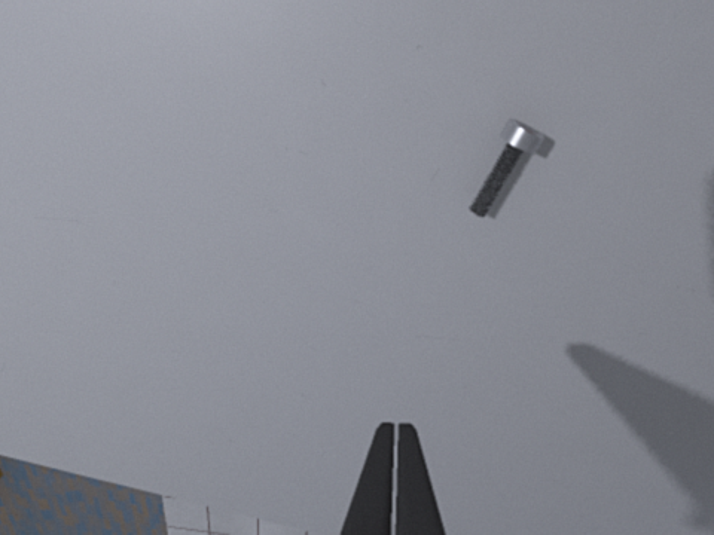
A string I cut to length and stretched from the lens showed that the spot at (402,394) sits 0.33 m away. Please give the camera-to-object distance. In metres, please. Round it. From what you told me, 0.33 m.
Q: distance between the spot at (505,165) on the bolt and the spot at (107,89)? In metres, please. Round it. Straight line: 0.21 m.
